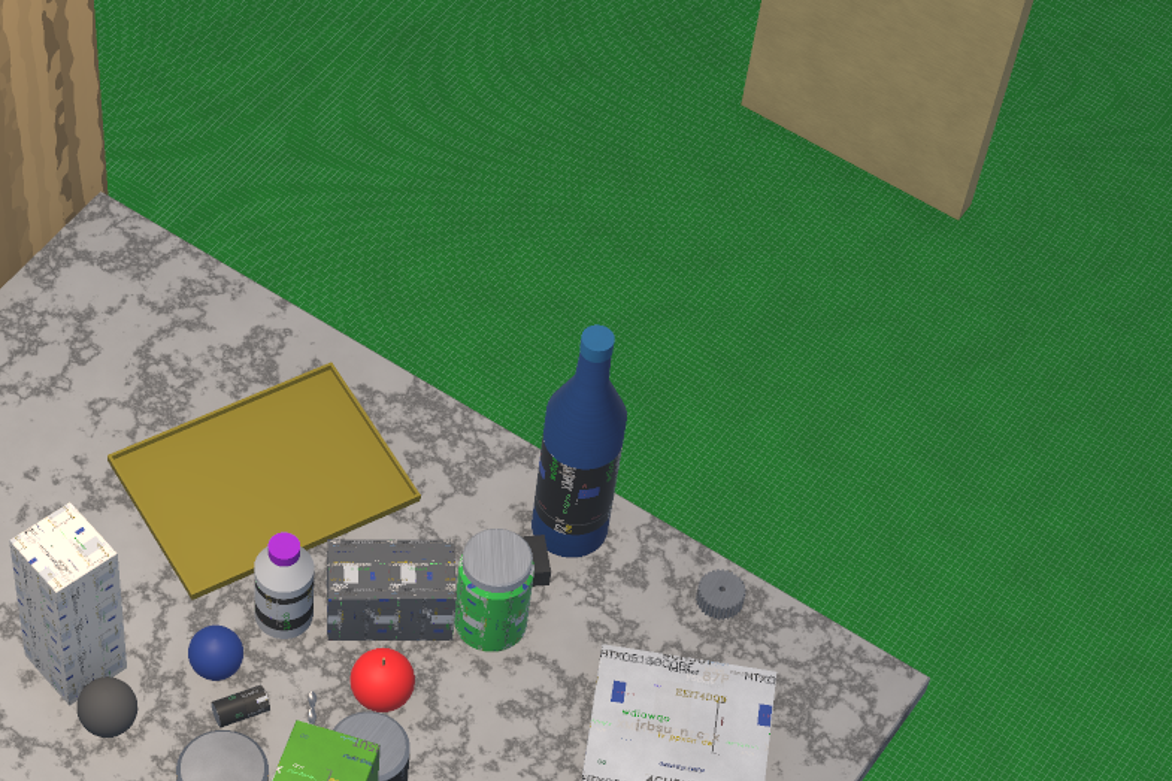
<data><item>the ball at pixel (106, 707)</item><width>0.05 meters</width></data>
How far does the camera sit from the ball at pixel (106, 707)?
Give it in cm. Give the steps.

True span = 5.0 cm (from the question)
Edge pixels: (76, 707), (136, 707)
Apparent span = 136 − 76 = 60 px
Focal length ≈ 2890 px
Depth = focal length × true span / apparent span = 2890 × 5.0 / 60 = 240.8 cm
